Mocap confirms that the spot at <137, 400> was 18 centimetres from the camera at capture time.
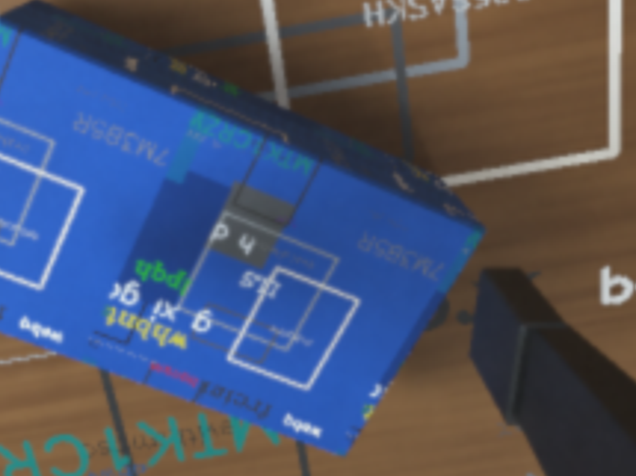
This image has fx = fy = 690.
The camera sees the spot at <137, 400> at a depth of 18 centimetres.
